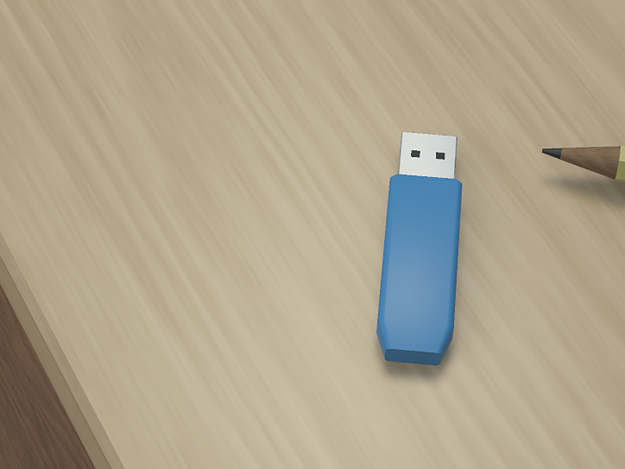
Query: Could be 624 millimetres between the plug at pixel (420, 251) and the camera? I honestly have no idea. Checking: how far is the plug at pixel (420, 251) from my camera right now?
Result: roughly 358 millimetres
